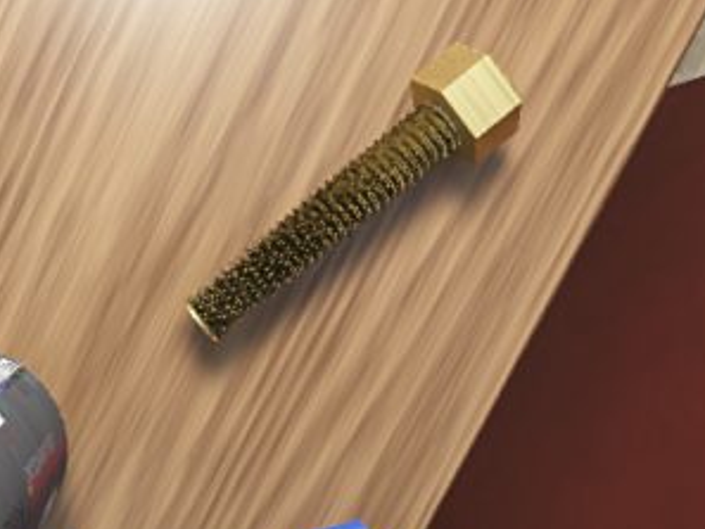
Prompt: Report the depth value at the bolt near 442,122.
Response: 26.6 cm

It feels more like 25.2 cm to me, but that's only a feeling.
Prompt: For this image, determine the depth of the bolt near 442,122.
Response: 26.6 cm

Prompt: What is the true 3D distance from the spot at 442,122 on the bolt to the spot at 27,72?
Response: 14 cm

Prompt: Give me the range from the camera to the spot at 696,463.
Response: 72.4 cm

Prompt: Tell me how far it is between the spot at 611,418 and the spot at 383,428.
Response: 63.5 cm

